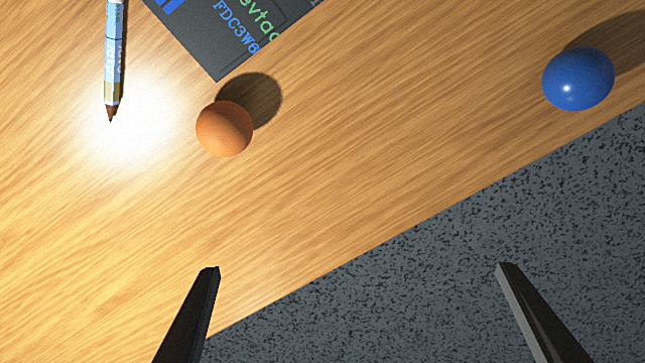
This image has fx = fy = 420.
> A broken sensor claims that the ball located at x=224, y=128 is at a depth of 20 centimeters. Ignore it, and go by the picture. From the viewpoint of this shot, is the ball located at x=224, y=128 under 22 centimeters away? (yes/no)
no
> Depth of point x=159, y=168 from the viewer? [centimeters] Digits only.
34
